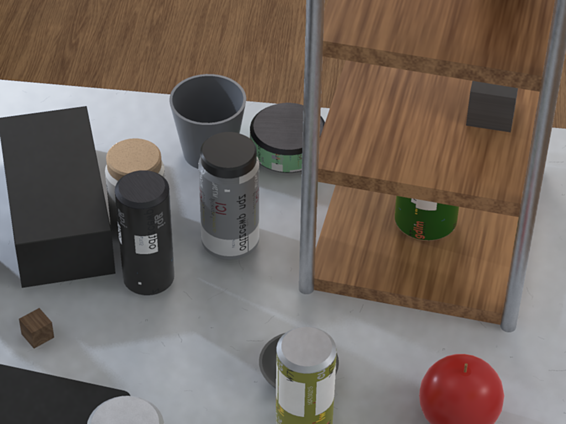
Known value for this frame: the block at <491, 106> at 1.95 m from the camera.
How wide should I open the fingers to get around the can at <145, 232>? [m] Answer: 0.07
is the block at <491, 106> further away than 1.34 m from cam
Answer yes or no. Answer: Yes
